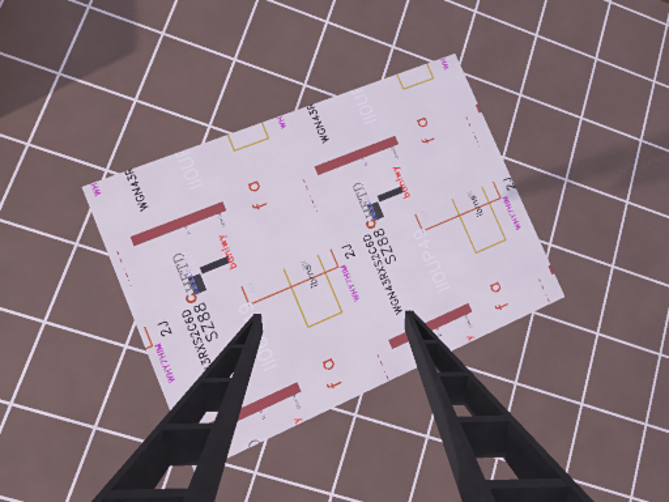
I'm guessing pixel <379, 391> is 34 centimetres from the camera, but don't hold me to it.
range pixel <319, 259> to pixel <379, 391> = 10 centimetres
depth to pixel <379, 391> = 28 centimetres
